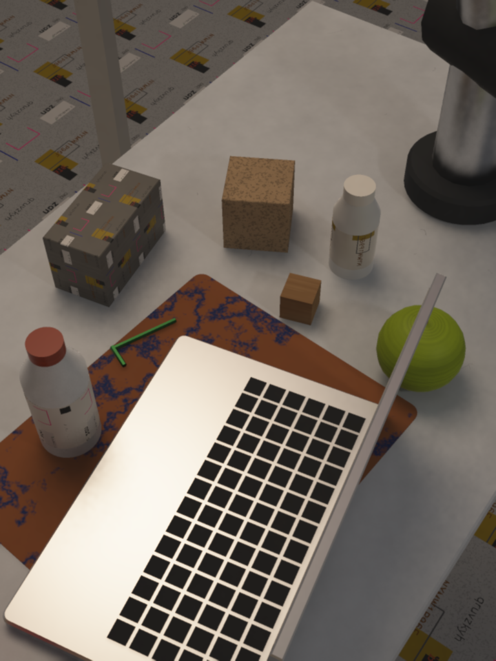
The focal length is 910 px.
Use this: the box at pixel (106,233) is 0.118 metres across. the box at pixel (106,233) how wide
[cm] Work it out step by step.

Real span = 11.8 cm (given)
There's nothing to calculate: the width is 11.8 cm.
